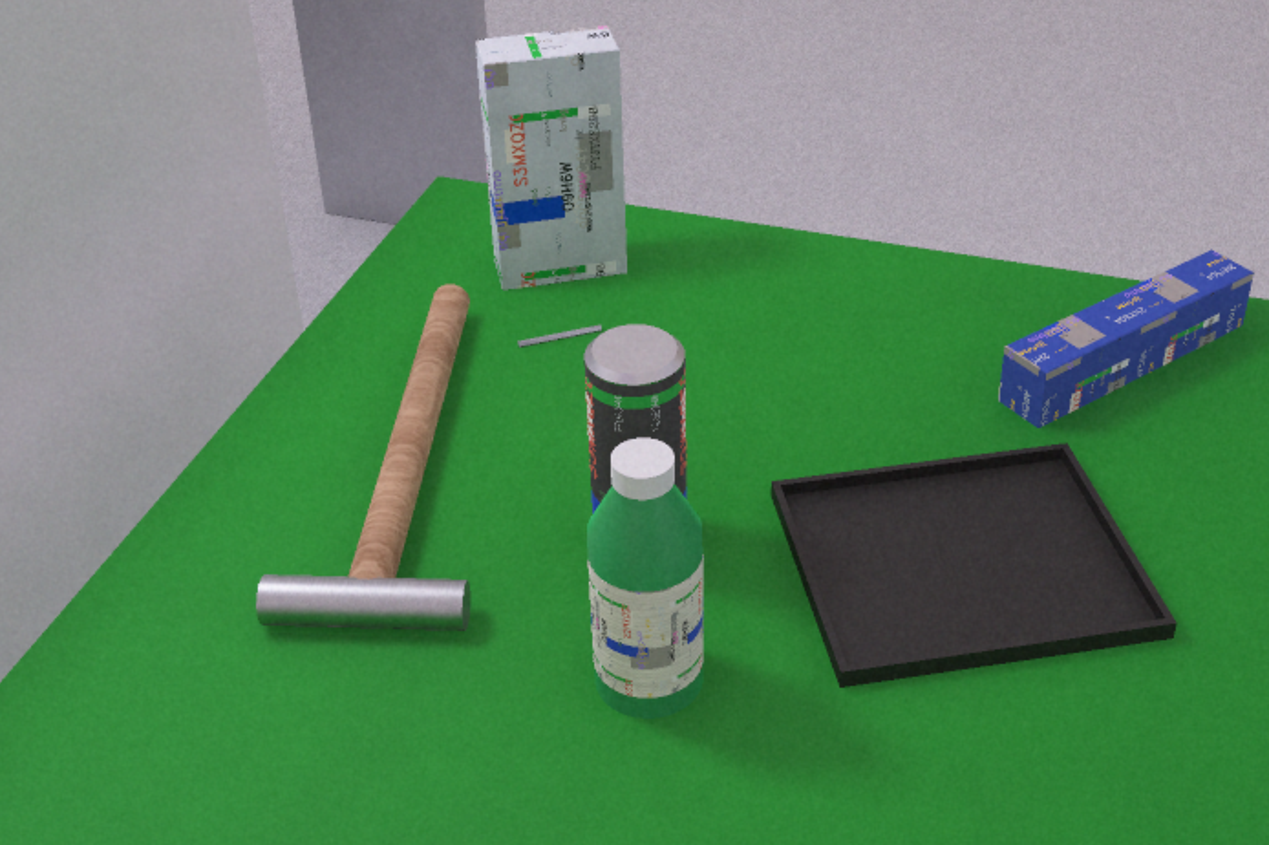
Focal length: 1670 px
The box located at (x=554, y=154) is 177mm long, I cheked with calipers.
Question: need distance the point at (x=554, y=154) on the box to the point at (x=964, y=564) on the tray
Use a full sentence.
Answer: The point at (x=554, y=154) on the box and the point at (x=964, y=564) on the tray are 394mm apart.

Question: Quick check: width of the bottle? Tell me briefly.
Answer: The physical width of the bottle comes out to 54mm.

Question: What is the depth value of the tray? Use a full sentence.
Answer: Relative to the camera, the tray sits at a depth of 928mm.

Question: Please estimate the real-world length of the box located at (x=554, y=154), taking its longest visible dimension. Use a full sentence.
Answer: The true length of the box located at (x=554, y=154), not its pixel size, is 177mm.

